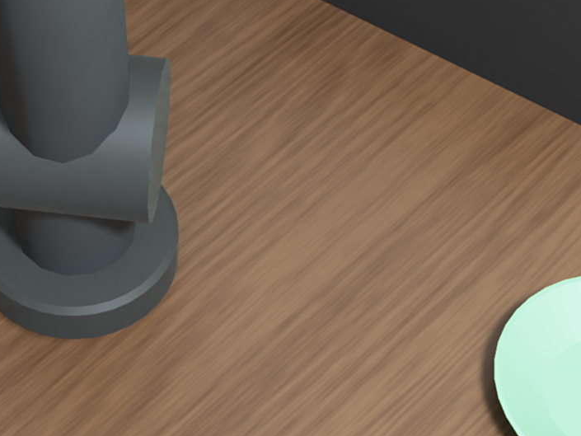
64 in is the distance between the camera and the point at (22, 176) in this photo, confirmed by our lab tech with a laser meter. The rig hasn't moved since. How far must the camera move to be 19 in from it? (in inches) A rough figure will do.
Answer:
45 in
